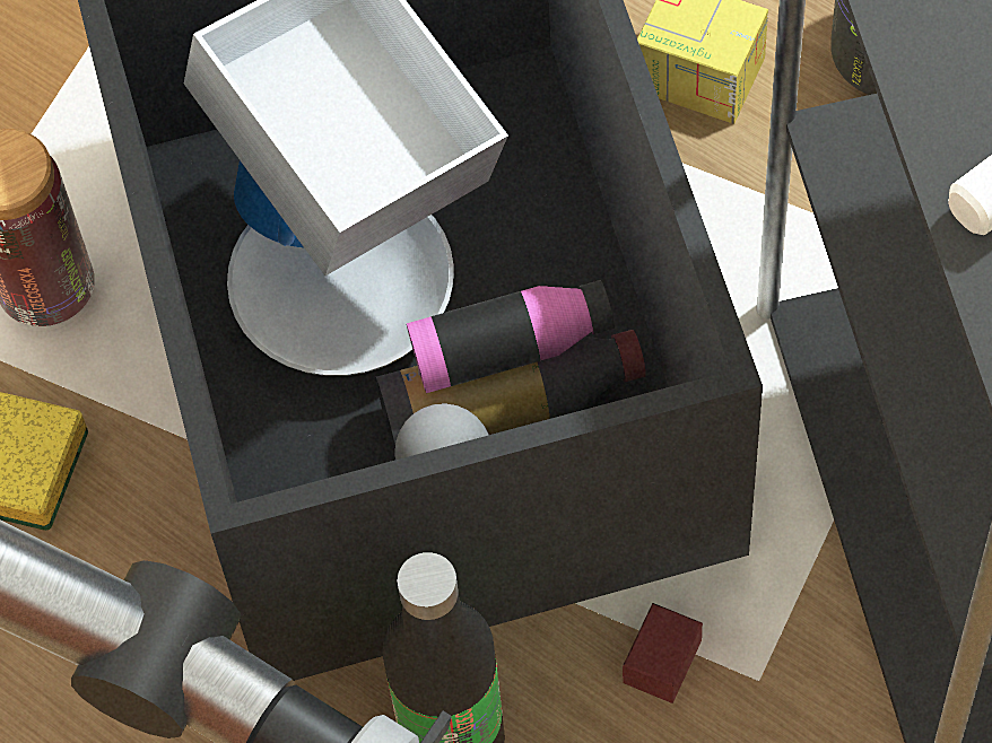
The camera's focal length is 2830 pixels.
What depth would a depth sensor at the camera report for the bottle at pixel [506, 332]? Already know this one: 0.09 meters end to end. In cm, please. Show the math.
True span: about 9.0 cm (from the question)
Opposite edges: (416, 358), (608, 303)
Span in the image = sqrt((608 - 416)^2 + (358 - 303)^2) = 200 px
Depth = focal length * true span / span in the image = 2830 * 9.0 / 200 = 127.3 cm
